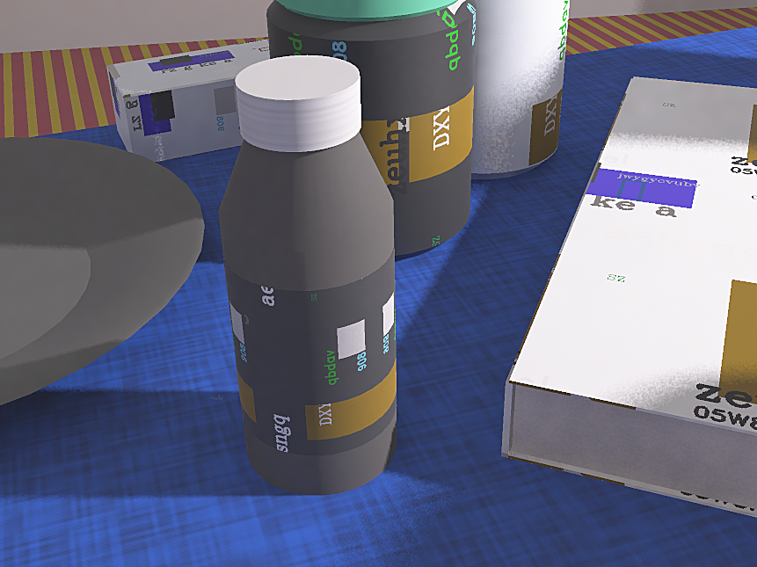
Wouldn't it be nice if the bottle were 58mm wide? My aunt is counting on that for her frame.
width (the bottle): 43mm
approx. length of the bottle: 121mm
